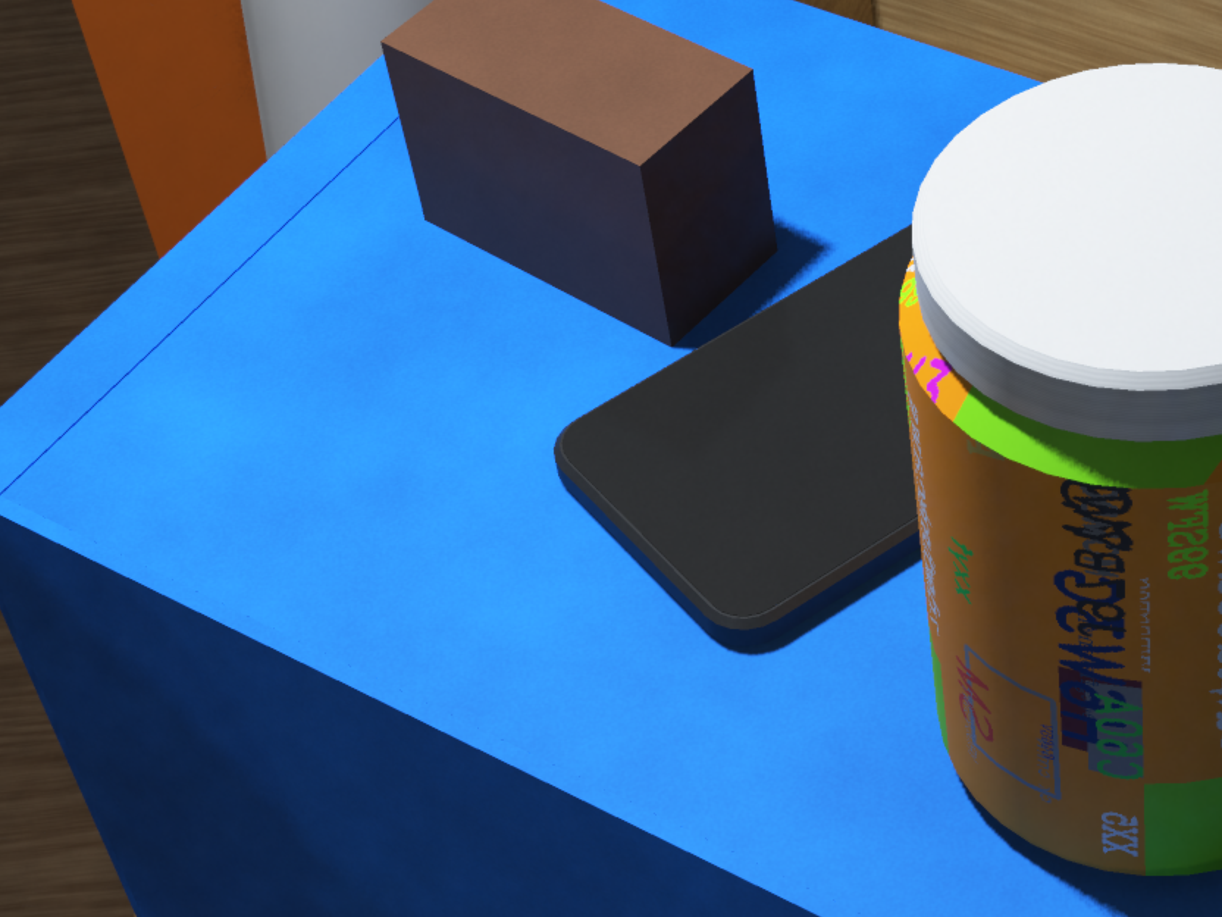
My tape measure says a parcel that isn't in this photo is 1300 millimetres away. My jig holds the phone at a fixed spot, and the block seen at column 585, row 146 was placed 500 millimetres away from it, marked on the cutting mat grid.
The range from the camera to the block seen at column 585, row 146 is 500 millimetres.
